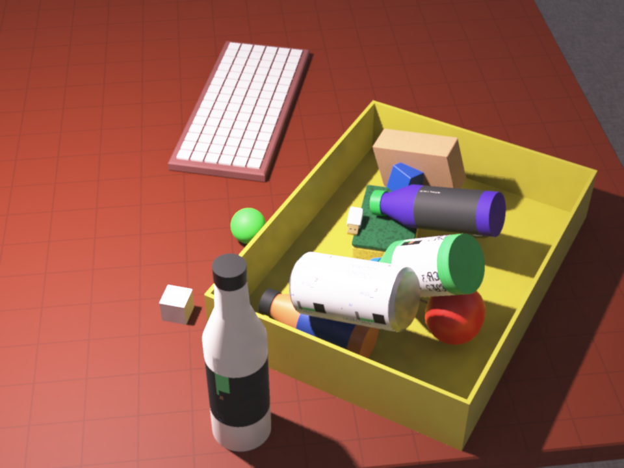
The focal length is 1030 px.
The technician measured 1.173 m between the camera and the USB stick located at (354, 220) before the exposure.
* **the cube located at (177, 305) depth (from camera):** 1.099 m
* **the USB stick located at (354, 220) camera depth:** 1.173 m
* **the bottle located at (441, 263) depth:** 1.007 m
